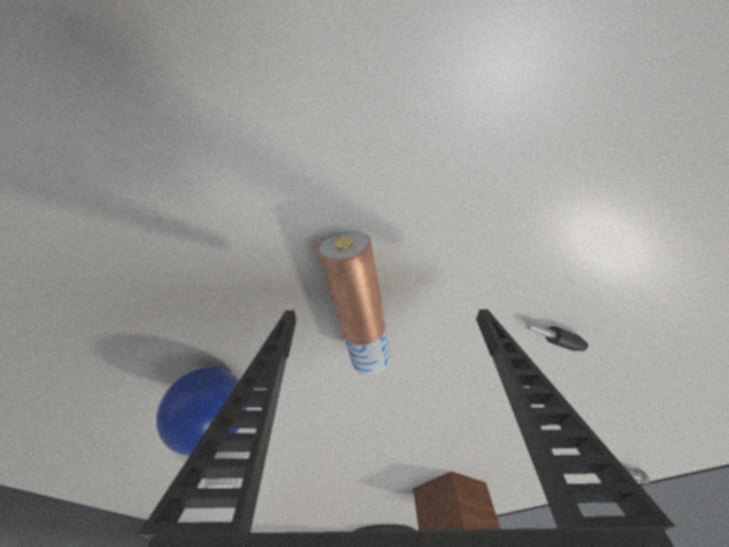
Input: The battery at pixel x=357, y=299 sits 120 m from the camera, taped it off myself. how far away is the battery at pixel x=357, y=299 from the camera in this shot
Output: 120 m can't be right. It looks like about 116 mm.
